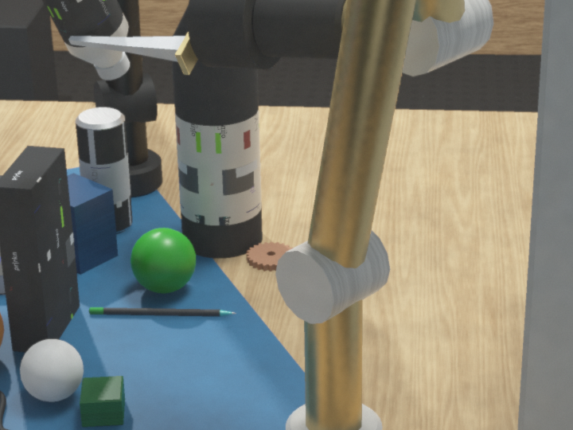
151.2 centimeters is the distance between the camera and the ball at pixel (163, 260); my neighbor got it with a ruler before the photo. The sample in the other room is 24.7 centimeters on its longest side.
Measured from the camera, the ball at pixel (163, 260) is 151.2 centimeters away.
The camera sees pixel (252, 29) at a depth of 122.4 centimeters.
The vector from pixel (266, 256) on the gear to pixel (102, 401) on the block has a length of 32.8 centimeters.
